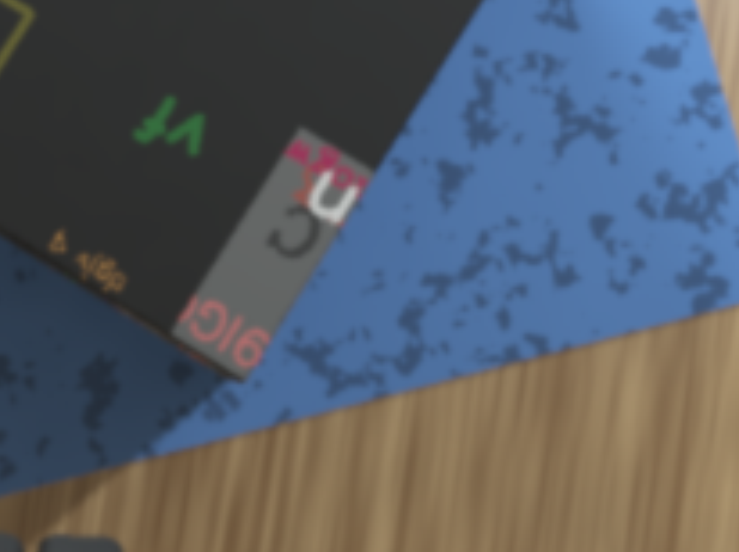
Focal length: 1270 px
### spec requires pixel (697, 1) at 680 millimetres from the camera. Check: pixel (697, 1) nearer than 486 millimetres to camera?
yes

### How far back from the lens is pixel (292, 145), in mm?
~270 millimetres

